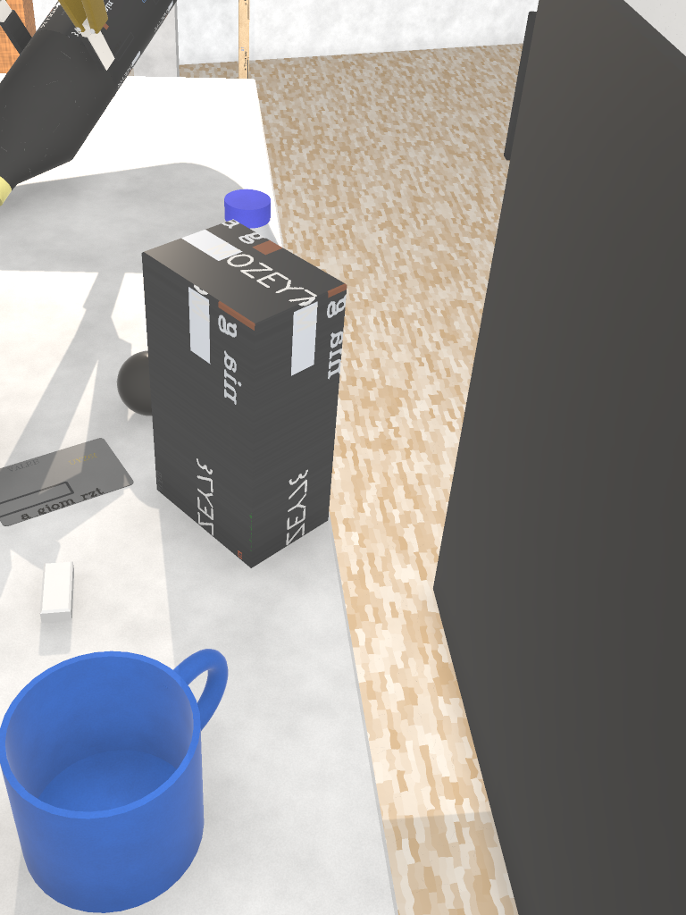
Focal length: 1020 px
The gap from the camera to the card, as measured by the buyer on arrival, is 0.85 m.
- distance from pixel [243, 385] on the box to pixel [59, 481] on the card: 0.24 m
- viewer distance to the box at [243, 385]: 0.69 m
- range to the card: 0.85 m
